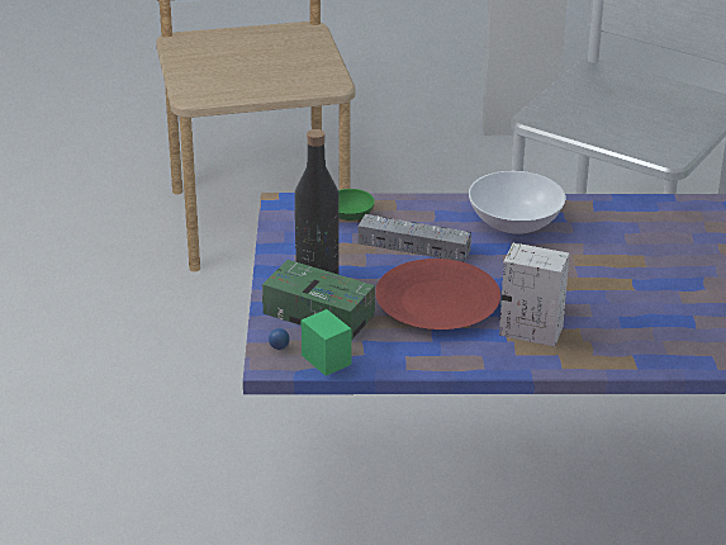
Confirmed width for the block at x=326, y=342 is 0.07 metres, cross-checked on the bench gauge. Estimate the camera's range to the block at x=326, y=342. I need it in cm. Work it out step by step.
True size ≈ 7.0 cm (given)
Edge pixels: (302, 342), (350, 342)
Apparent size = 350 − 302 = 48 px
Focal length ≈ 1580 px
Depth = focal length × true size / apparent size = 1580 × 7.0 / 48 = 230.4 cm
